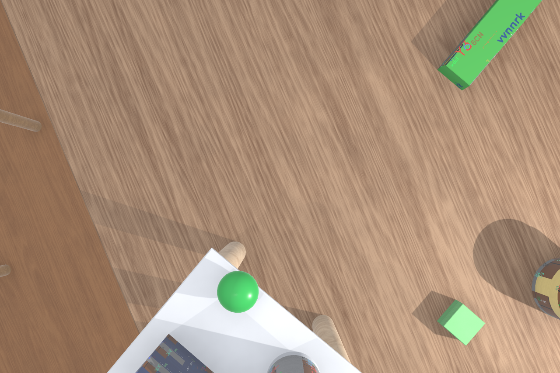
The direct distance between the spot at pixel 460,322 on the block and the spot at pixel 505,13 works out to 16 in.
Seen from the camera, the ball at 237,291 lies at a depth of 24 in.
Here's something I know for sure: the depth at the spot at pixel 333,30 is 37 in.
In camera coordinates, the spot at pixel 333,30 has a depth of 37 in.
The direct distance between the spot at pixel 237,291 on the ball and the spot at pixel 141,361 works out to 5 in.
